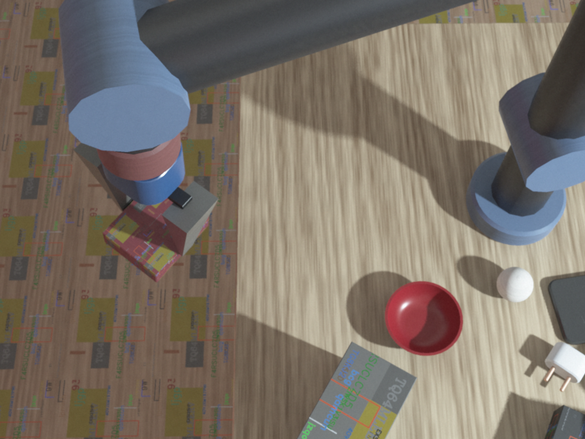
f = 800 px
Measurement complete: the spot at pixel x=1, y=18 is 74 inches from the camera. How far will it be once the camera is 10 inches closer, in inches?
64 inches
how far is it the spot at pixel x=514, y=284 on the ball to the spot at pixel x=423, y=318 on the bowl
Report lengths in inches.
About 4.2 inches
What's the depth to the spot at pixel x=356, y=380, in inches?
About 31.9 inches
